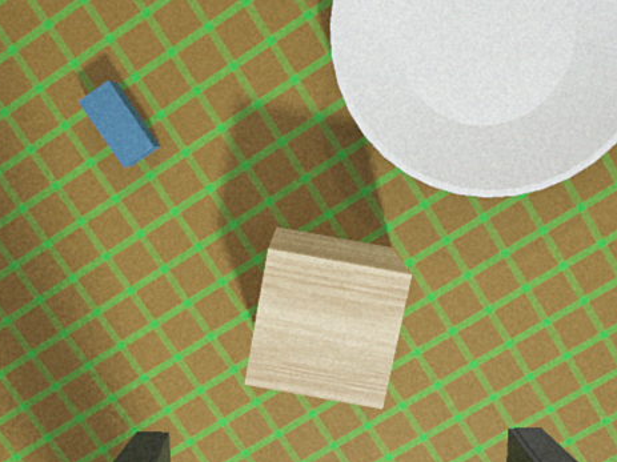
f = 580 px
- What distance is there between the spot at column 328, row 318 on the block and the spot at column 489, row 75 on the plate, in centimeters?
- Roughly 13.5 cm.
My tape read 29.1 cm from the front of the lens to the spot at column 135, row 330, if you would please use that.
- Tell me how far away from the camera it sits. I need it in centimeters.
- 29.1 cm.
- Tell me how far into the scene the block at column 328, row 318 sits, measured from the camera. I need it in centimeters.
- Roughly 23 cm.
